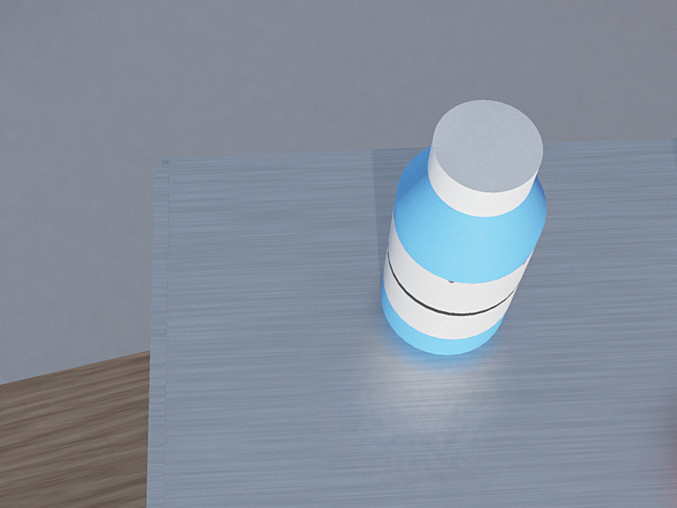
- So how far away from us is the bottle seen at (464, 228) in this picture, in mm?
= 277
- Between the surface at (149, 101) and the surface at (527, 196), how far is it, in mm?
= 1514
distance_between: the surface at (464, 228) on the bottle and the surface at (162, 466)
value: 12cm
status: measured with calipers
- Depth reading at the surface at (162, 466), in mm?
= 300
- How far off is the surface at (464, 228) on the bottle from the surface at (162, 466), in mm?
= 120
